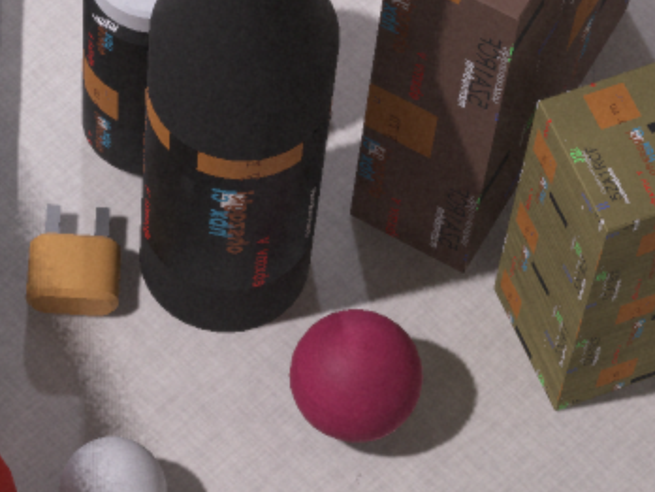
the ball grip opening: 0.06 metres
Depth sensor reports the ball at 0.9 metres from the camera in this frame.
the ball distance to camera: 0.9 metres
